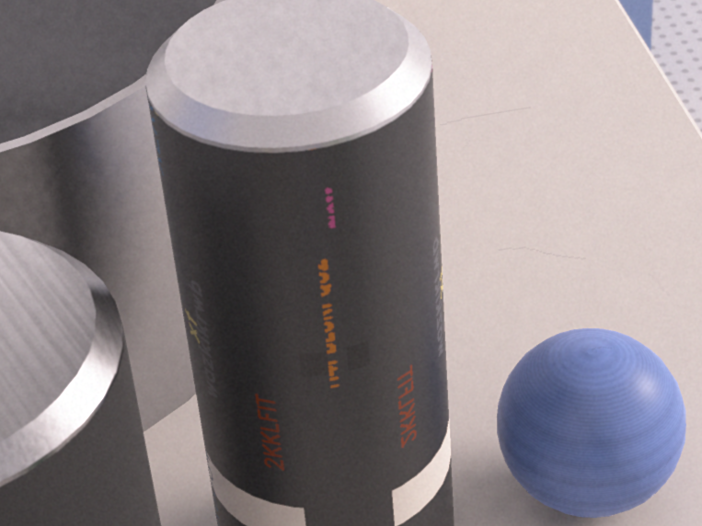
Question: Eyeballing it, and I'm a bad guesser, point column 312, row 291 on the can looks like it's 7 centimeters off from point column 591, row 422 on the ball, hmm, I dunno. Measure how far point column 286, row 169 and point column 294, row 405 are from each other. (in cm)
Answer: 5.6 cm

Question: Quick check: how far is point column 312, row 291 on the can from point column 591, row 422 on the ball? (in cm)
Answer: 8.6 cm

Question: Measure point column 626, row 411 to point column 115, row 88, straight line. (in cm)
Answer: 22 cm

